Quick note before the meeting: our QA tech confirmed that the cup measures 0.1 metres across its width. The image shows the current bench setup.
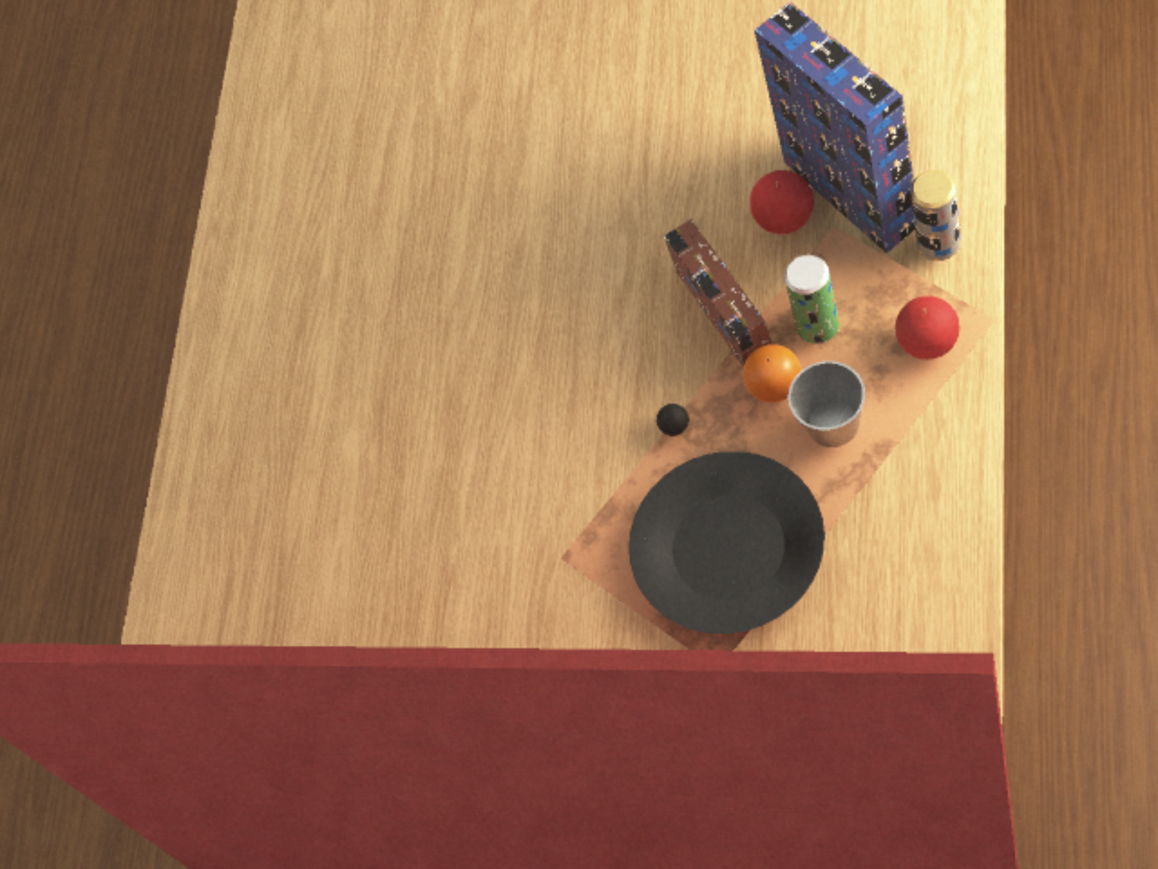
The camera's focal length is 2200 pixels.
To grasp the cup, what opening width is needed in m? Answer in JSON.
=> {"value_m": 0.1}
